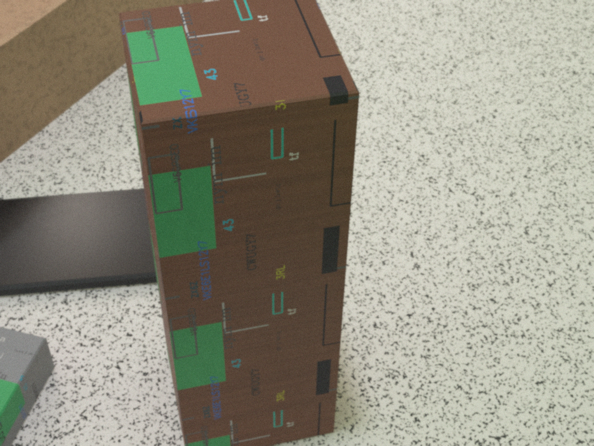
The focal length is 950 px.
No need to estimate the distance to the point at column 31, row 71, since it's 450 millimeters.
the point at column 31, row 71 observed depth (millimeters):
450
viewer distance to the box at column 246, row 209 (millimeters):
259
